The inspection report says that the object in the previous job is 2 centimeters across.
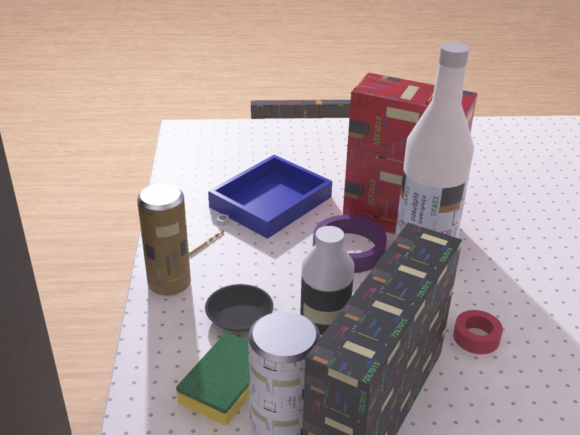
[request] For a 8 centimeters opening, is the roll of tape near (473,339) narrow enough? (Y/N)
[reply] Y
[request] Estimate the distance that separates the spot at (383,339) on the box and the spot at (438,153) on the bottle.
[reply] 27 centimeters
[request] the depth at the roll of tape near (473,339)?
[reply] 81 centimeters
